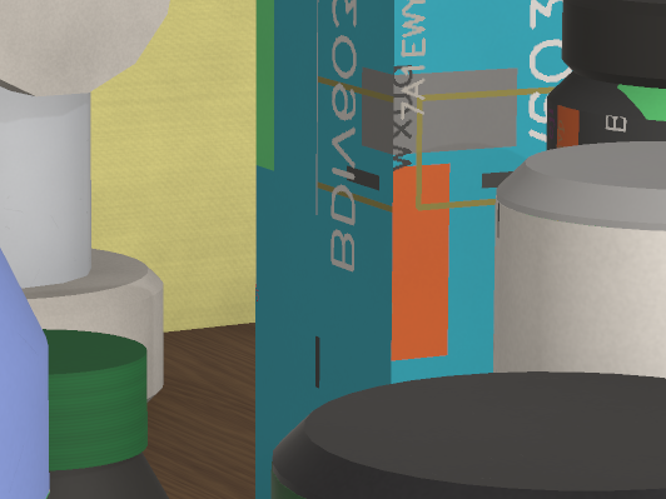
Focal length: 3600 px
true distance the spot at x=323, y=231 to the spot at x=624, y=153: 22cm
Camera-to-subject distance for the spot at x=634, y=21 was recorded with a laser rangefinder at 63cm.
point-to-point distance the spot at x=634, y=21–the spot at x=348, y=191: 11cm
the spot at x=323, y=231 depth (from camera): 74cm
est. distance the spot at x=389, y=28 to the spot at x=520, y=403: 25cm
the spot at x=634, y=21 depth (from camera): 63cm
